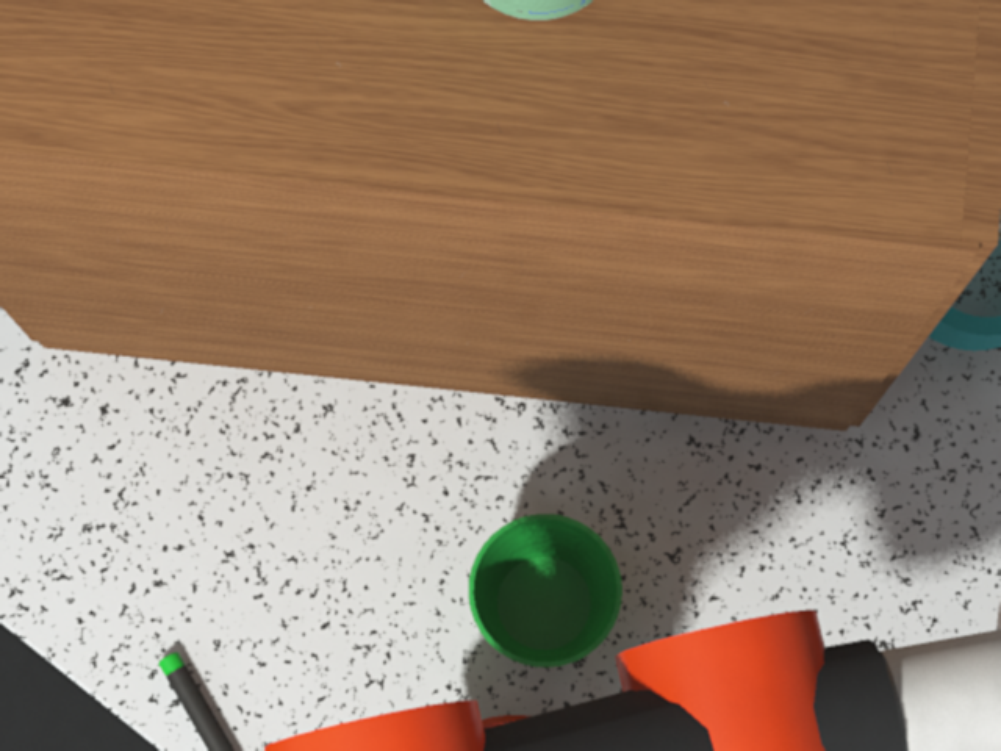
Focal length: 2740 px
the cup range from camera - 1.62 m.
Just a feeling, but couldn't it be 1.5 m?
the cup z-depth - 1.62 m.
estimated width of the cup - 0.09 m.
